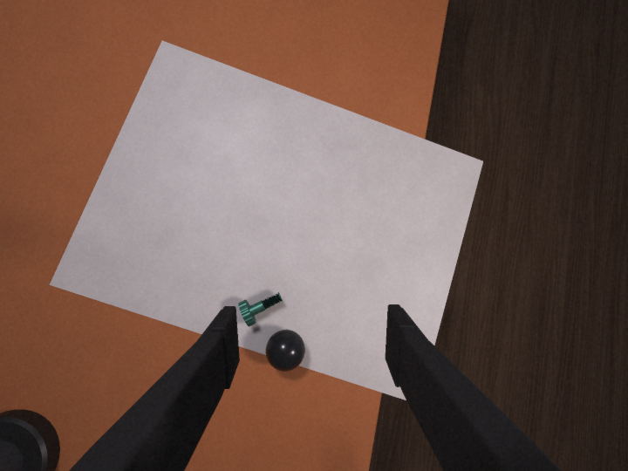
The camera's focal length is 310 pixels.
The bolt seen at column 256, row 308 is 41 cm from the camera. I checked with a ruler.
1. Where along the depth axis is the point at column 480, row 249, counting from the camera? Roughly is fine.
166 cm
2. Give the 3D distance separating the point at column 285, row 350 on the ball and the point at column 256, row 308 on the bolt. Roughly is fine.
7 cm
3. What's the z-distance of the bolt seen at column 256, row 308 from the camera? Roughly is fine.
41 cm
